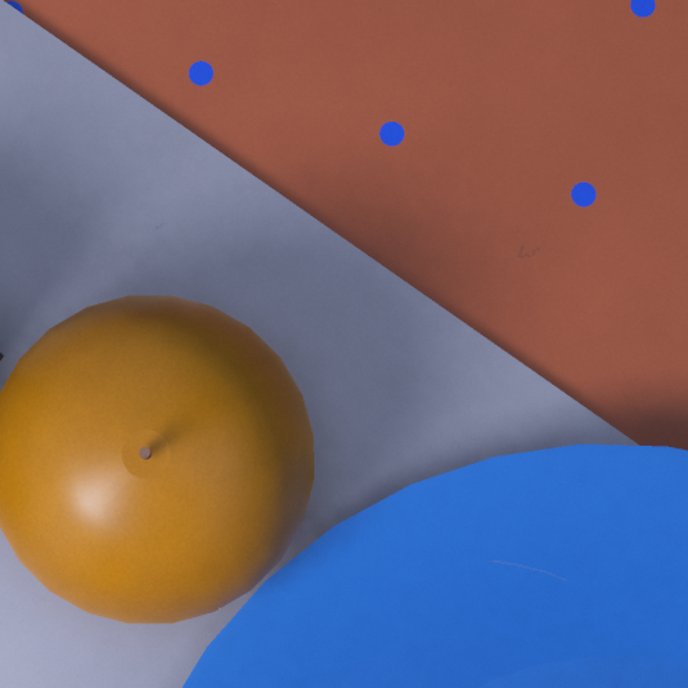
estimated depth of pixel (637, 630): 902 mm
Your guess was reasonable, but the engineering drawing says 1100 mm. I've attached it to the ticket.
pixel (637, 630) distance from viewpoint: 1100 mm
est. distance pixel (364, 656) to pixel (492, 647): 38 mm
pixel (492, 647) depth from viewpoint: 1098 mm
